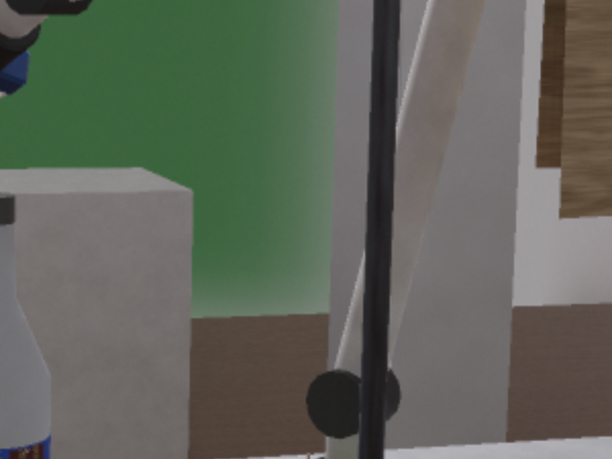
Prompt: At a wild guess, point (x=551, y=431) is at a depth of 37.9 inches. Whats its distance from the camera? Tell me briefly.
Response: I'd estimate 176.2 inches.

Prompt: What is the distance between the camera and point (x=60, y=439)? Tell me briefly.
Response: Estimated at 151.7 inches.

